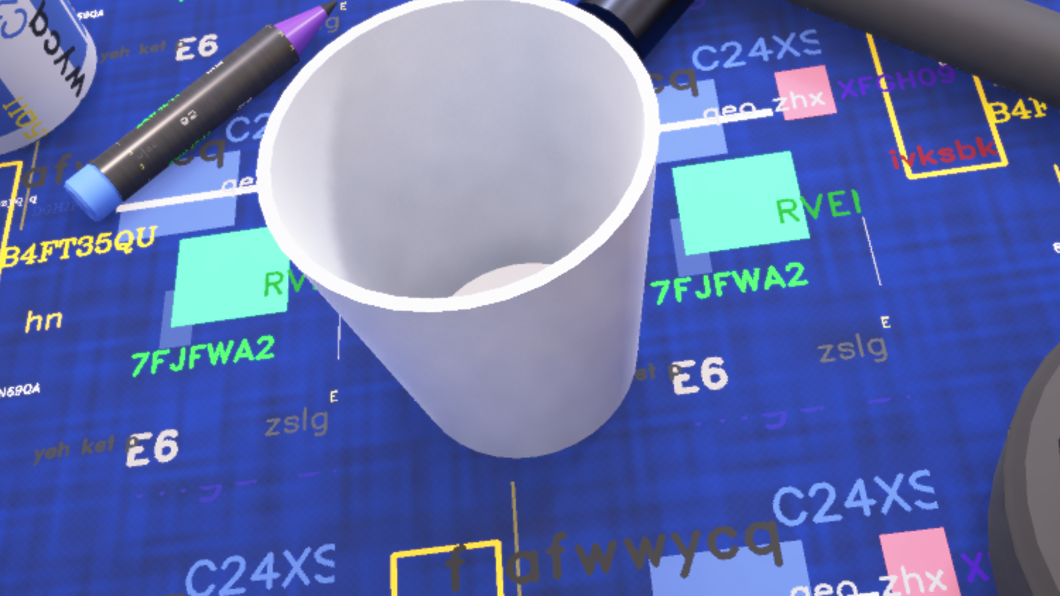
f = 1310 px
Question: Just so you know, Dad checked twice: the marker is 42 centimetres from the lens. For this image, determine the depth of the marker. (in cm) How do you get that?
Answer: Distance = 42.0 cm, as given
No estimate is needed, so the answer is 42.0 cm.
